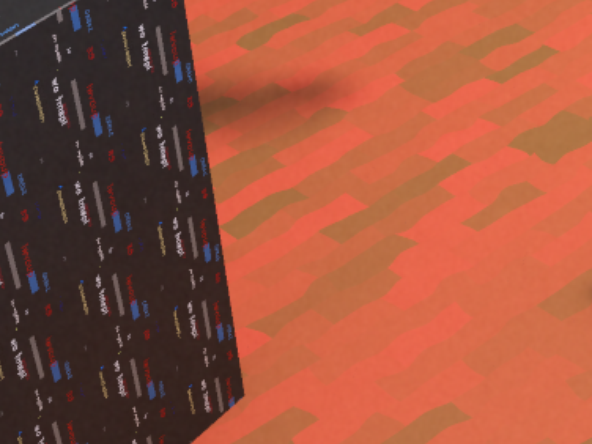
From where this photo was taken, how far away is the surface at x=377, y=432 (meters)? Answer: ~0.882 m
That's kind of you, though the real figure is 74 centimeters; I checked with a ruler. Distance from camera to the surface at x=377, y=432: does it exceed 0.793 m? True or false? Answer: False
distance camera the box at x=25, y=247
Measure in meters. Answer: ~0.604 m
